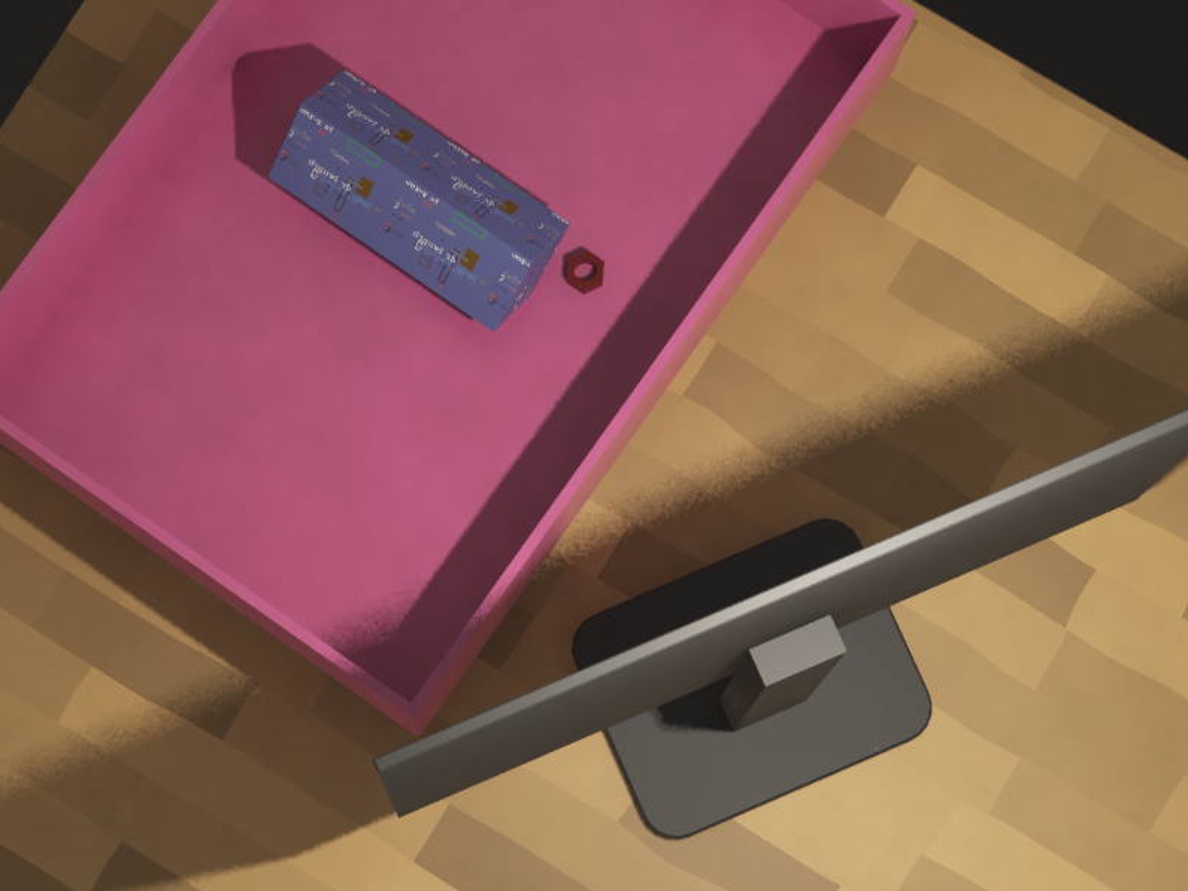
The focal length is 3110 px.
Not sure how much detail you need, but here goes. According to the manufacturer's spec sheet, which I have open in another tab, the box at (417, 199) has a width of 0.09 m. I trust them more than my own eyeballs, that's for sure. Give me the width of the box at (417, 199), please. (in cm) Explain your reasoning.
Physical size = 9.0 cm (given)
No estimate is needed, so the answer is 9.0 cm.
